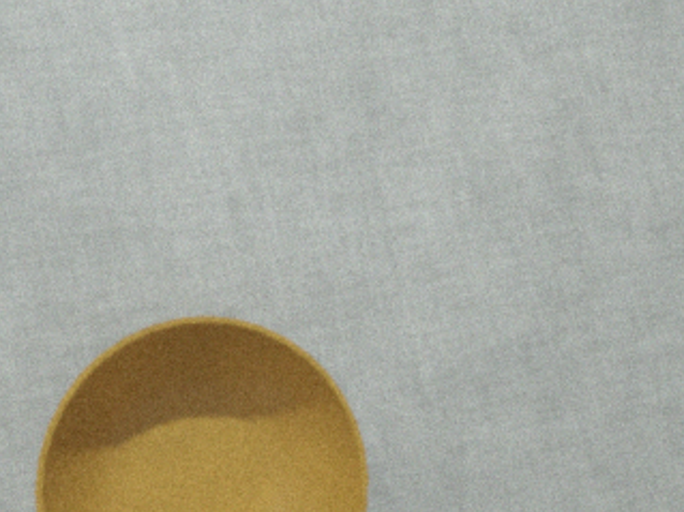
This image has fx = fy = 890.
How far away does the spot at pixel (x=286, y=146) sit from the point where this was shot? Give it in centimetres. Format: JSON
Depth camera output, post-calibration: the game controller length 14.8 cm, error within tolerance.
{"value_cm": 49.3}
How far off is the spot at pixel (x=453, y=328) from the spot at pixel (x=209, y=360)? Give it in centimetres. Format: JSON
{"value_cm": 14.8}
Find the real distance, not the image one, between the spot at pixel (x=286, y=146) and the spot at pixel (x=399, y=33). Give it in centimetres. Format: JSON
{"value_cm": 10.5}
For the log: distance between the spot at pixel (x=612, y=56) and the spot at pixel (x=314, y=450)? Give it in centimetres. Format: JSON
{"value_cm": 32.9}
